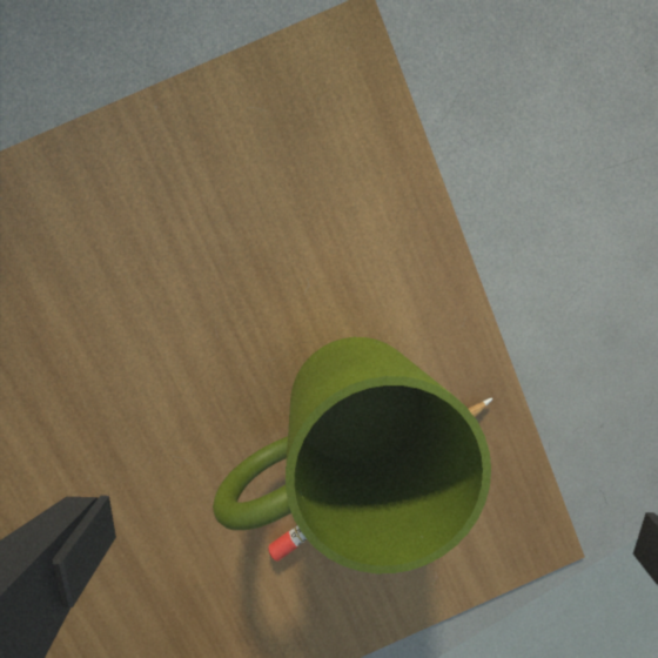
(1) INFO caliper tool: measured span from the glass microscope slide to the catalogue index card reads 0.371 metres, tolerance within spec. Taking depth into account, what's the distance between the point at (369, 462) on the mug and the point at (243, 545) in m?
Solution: About 0.084 metres.
